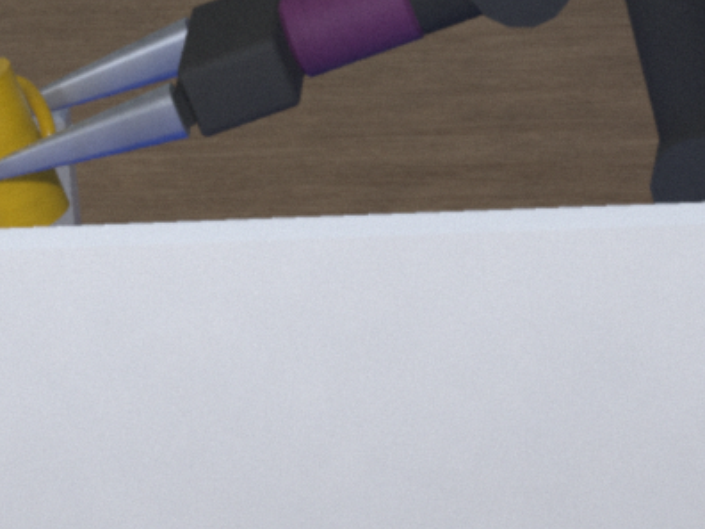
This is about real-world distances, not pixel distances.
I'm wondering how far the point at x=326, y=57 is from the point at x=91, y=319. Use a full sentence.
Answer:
The distance from the point at x=91, y=319 to the point at x=326, y=57 is 3.1 feet.
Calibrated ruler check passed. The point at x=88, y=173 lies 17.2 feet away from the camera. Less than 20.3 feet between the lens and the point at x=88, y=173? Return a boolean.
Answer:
true
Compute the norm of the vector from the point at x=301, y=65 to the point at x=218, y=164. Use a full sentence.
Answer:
The direct distance between the point at x=301, y=65 and the point at x=218, y=164 works out to 8.2 feet.
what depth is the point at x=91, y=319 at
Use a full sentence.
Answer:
The point at x=91, y=319 sits 5.9 feet from the camera.
